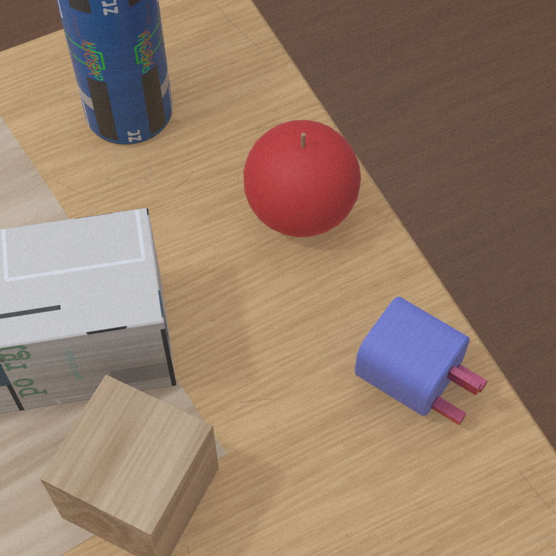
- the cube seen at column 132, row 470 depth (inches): 19.3
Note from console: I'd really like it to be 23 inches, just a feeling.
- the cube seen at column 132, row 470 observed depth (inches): 19.3
